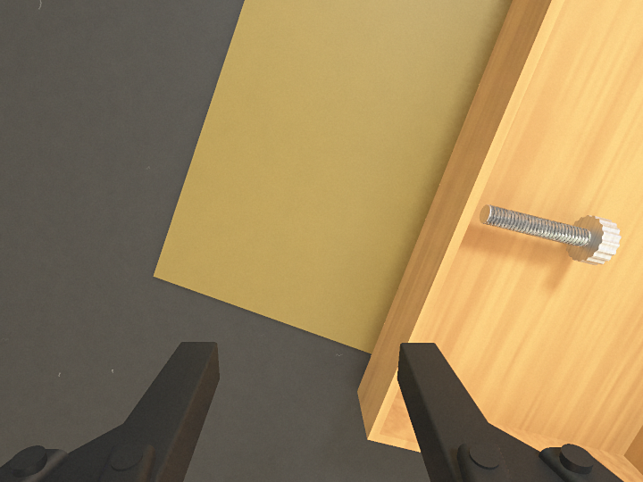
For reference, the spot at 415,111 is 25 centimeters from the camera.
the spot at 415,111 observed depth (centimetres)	25
